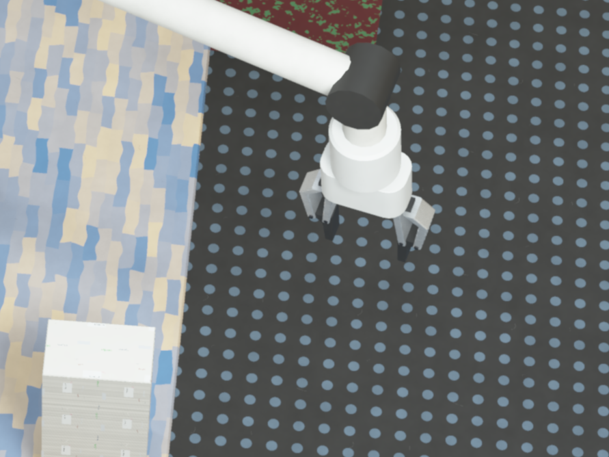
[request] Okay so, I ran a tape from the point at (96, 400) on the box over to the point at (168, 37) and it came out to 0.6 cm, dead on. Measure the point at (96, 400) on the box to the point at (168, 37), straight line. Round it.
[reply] It looks closer to 0.6 metres, so I'd double-check that 0.6 cm.
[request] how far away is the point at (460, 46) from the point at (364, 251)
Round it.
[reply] 0.4 metres
